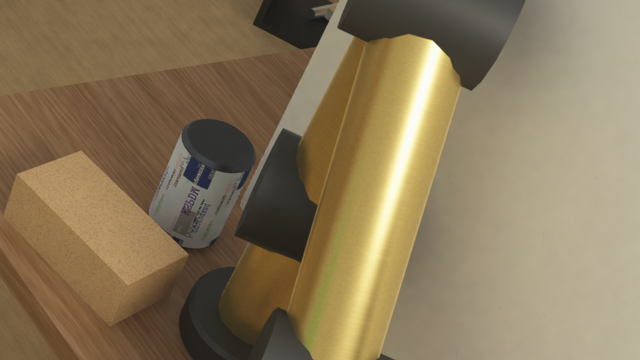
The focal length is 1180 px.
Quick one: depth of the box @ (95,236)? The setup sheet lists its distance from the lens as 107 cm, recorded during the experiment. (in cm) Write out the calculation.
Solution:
Distance = 107.0 cm (from the question)
So the depth is 107.0 cm.
